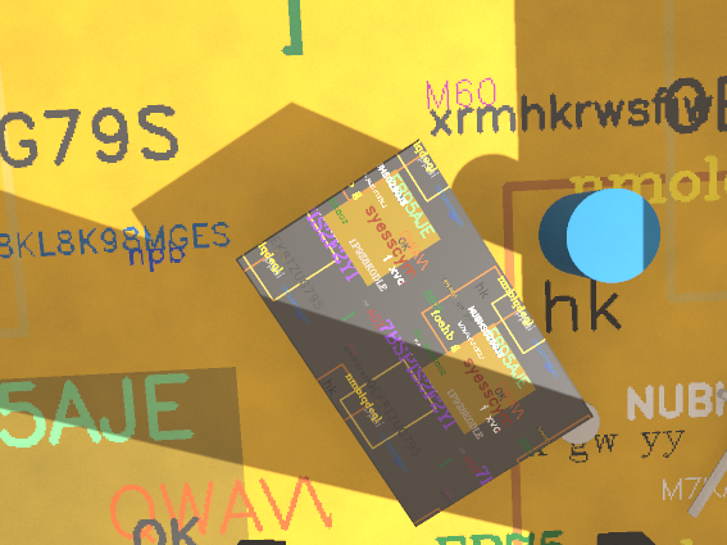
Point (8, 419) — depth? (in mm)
241
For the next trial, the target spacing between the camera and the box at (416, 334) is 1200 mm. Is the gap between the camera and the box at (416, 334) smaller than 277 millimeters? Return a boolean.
true
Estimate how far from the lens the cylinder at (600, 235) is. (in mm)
197
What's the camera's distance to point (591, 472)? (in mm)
239
